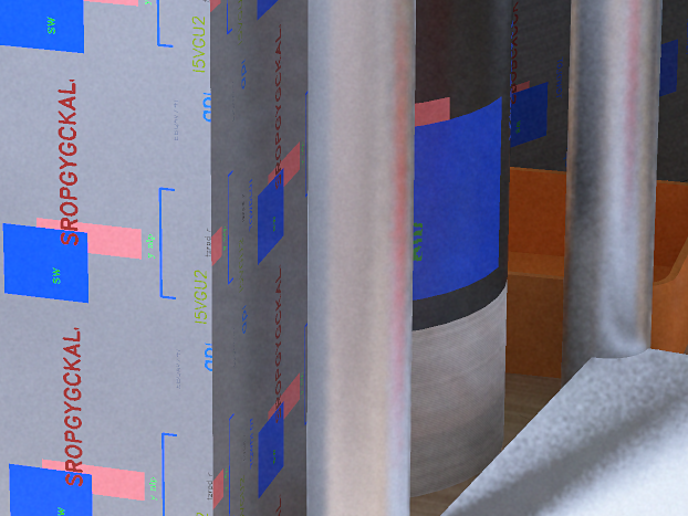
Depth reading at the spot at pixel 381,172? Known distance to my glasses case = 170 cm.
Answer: About 77.9 cm.
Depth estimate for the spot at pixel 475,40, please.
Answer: About 87.9 cm.
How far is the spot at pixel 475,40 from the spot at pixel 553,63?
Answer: About 16.9 cm.
